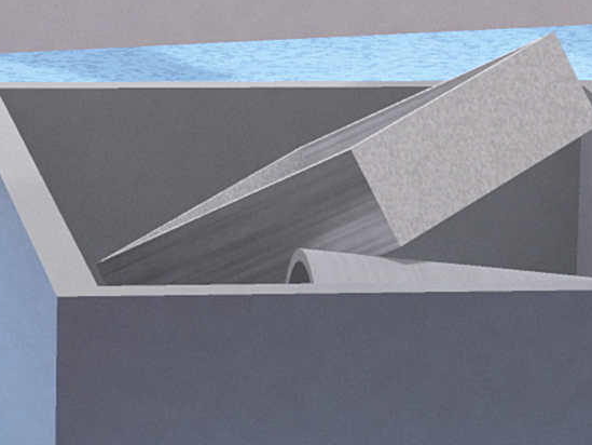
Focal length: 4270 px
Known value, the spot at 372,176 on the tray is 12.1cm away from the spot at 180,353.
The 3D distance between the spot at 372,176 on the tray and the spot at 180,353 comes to 12.1cm.
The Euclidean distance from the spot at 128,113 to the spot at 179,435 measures 39.1cm.
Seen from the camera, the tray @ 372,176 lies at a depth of 142.3cm.
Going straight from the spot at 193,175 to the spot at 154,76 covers 64cm.
